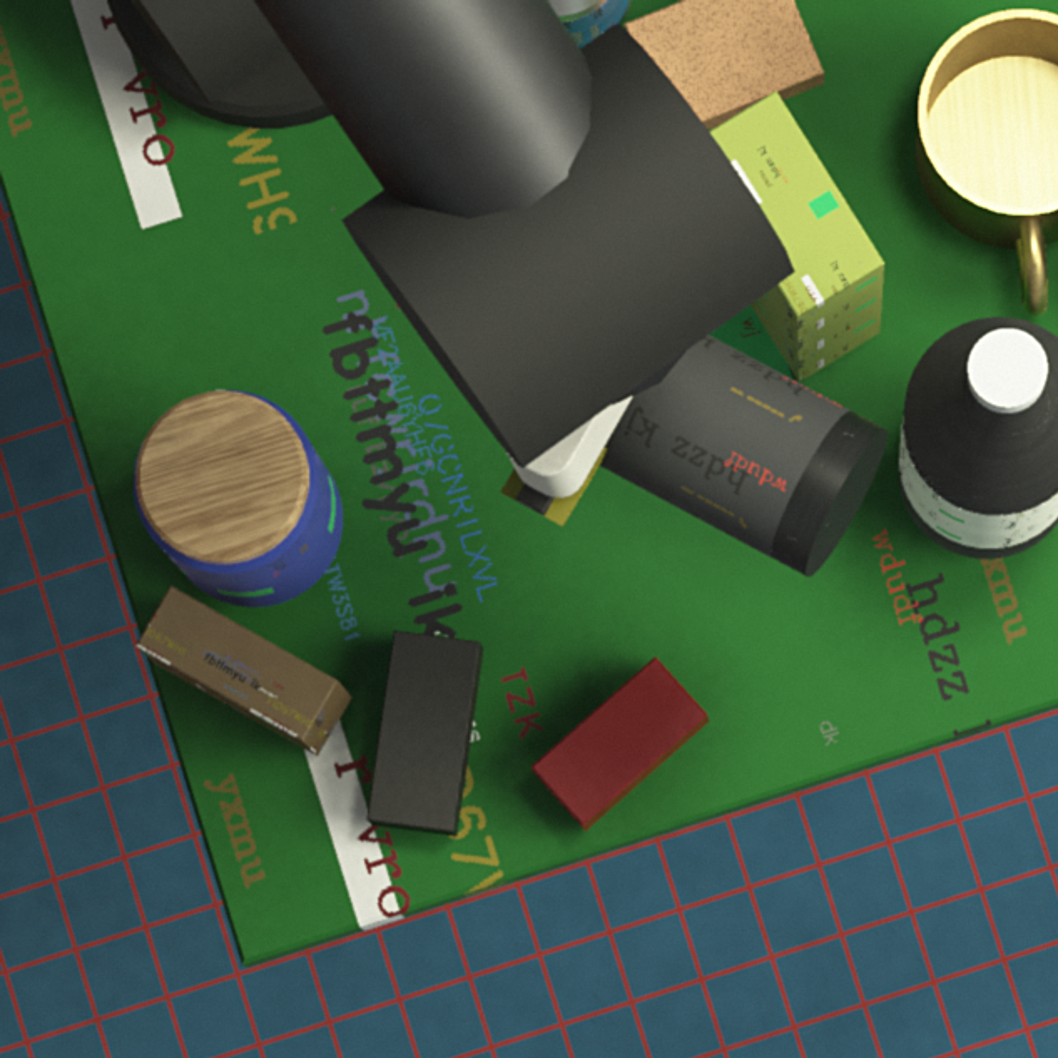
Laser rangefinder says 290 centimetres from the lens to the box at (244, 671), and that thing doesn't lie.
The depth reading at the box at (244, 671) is 290 centimetres.
